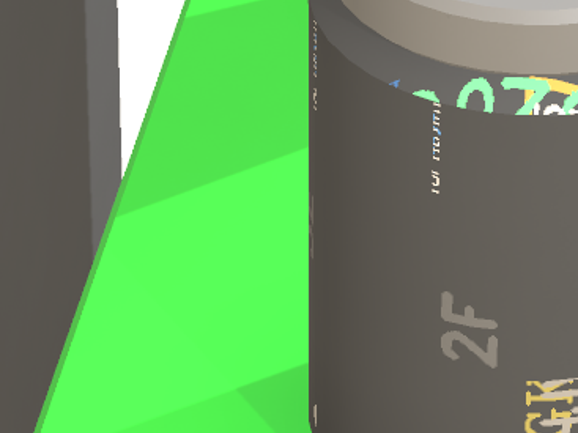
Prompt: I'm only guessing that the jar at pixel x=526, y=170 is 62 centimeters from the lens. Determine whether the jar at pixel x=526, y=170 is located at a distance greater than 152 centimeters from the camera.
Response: no

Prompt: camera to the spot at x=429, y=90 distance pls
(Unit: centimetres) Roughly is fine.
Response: 100 centimeters

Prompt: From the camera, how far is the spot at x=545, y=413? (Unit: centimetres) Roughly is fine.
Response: 104 centimeters

